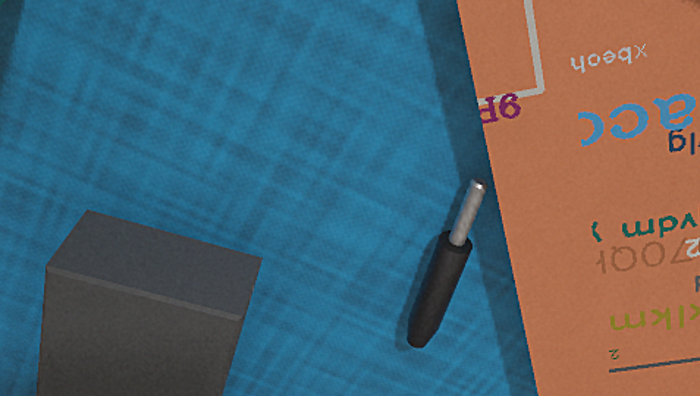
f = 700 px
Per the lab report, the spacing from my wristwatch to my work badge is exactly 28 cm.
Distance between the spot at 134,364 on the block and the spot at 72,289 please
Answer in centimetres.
2.5 cm
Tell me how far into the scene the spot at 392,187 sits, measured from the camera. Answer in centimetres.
16.3 cm
